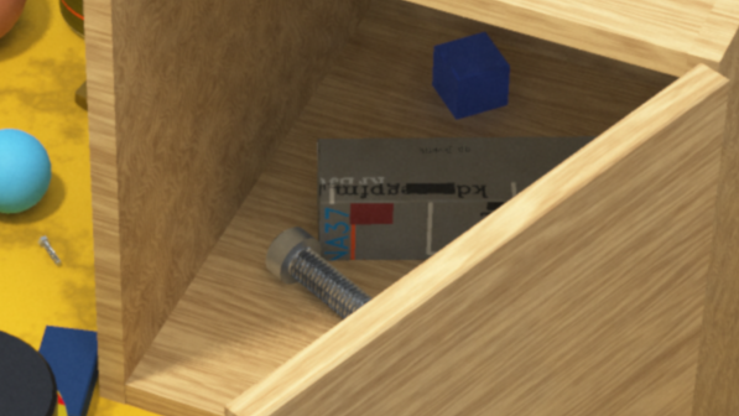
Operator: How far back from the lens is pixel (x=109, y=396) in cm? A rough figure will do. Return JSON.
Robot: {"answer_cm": 172}
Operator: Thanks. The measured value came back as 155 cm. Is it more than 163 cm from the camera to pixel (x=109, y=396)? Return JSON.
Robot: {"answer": false}
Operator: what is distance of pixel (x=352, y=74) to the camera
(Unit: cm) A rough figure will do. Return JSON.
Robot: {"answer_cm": 168}
